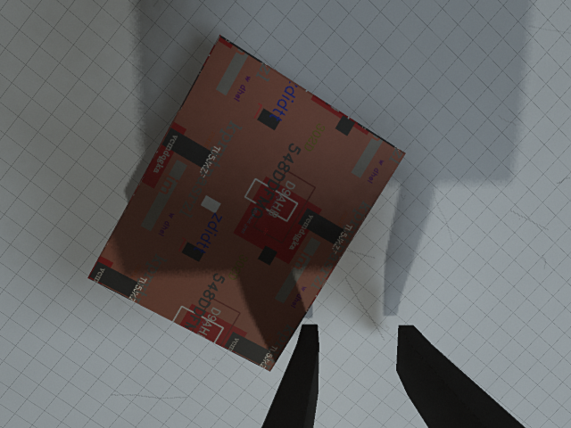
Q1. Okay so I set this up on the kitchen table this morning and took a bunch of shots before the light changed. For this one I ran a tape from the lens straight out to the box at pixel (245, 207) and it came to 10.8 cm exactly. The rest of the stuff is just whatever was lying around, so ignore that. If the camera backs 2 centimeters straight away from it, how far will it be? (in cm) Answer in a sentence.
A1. It works out to 12.8 centimeters.

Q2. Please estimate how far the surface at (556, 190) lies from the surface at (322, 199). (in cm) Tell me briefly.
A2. Straight line: 11.6 centimeters.

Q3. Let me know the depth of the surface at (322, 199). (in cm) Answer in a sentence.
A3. That's 10.7 centimeters.

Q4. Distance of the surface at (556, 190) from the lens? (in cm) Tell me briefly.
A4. Depth: 14.4 centimeters.

